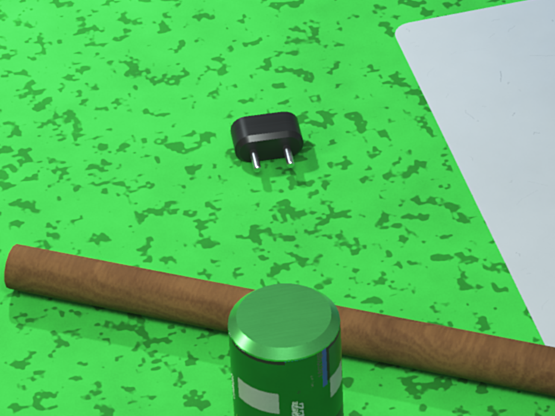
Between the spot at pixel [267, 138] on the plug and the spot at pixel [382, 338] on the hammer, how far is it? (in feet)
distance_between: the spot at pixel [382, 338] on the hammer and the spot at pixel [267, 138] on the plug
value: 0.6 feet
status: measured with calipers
0.6 feet
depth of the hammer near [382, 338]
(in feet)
Around 5.1 feet
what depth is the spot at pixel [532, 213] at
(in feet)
Around 5.5 feet
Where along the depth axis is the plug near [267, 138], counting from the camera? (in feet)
Around 5.6 feet
